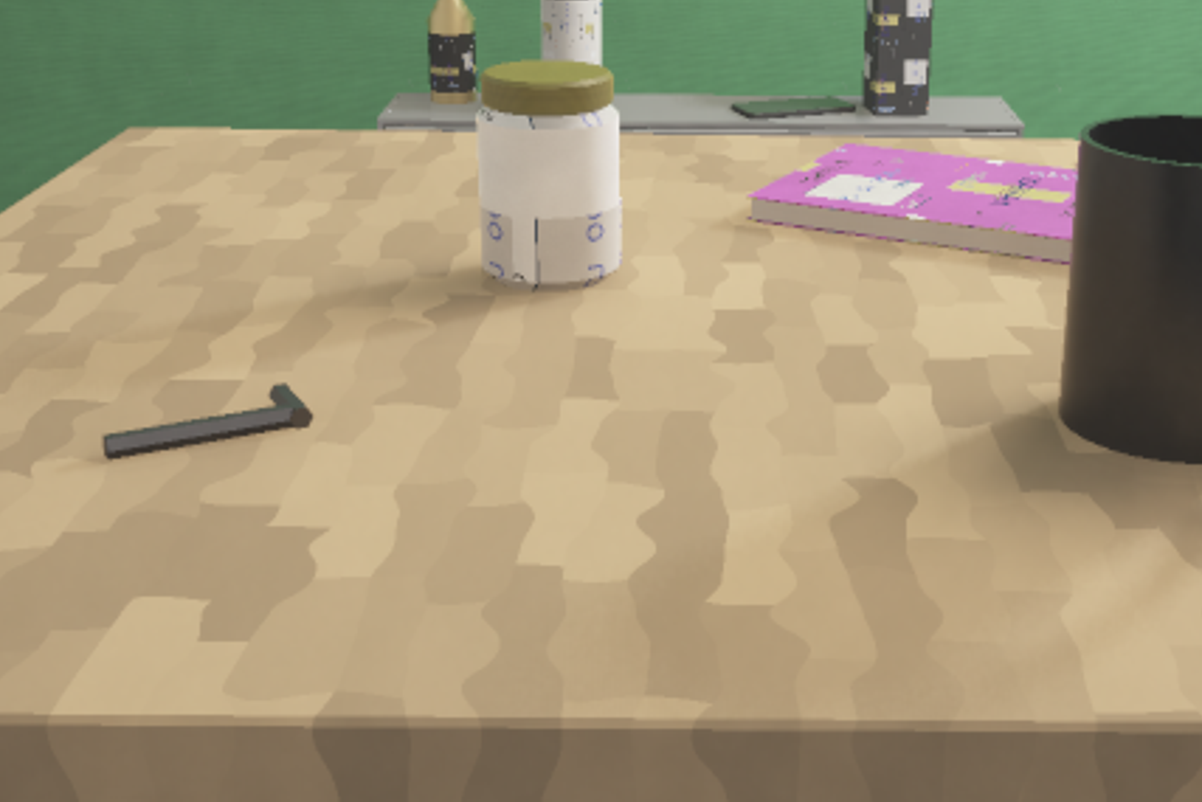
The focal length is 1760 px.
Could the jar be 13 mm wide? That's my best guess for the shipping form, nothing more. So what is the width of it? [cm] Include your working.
Distance from the camera ~ 79.5 cm
Edge pixels: (479, 175), (617, 175)
Span in the image = 617 - 479 = 138 px
Real span = distance from the camera * span in the image / focal length = 79.5 * 138 / 1760 = 6.2 cm
